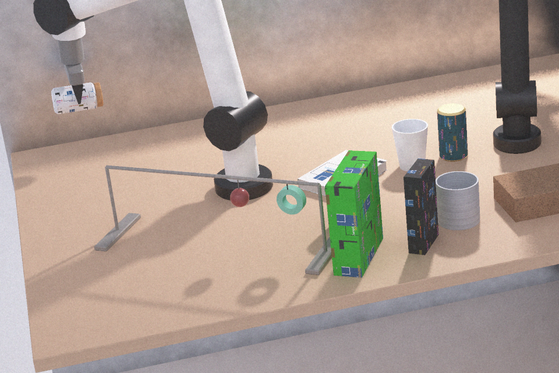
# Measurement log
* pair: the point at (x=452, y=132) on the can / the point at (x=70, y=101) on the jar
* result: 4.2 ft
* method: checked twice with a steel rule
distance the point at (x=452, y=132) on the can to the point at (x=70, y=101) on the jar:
4.2 ft
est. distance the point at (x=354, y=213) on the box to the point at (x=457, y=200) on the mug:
1.3 ft
